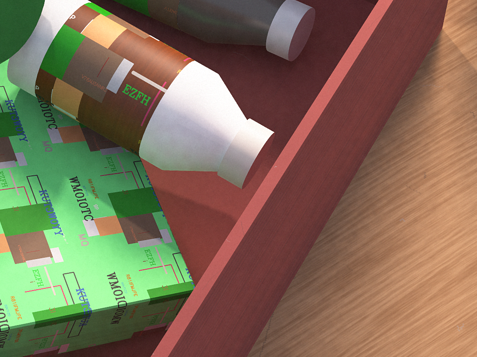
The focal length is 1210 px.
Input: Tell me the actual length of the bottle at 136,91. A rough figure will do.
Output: About 12 cm
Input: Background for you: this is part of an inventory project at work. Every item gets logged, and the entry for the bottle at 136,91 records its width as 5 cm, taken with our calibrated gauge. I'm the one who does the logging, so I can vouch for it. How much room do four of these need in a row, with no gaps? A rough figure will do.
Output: 20 cm
